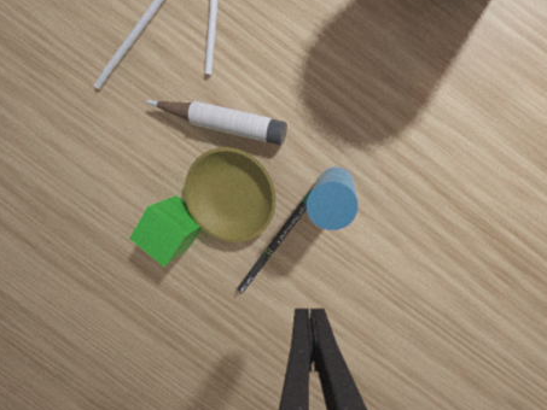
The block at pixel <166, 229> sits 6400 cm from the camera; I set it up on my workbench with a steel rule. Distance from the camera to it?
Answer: 6400 cm can't be right. It looks like about 22.6 cm.
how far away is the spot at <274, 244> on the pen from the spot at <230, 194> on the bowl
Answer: 6.1 cm
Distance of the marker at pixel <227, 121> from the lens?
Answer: 21 cm
